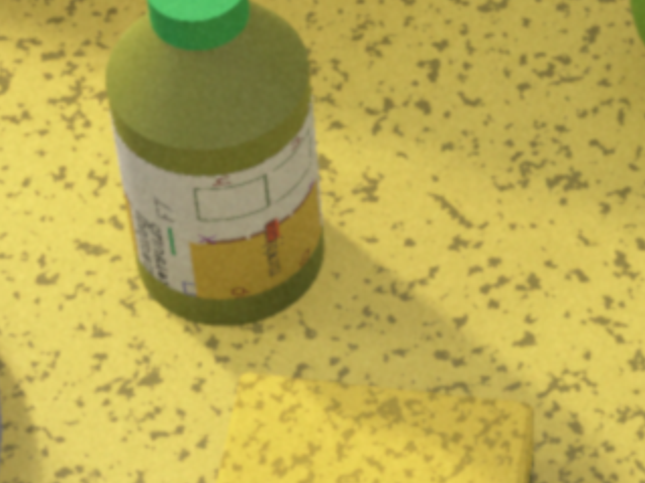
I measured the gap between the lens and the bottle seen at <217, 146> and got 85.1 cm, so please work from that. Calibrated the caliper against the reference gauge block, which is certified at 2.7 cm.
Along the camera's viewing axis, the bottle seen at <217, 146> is 85.1 cm out.
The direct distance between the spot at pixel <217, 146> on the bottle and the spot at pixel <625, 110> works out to 18 cm.
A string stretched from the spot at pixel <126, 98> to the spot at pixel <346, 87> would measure 14 cm.
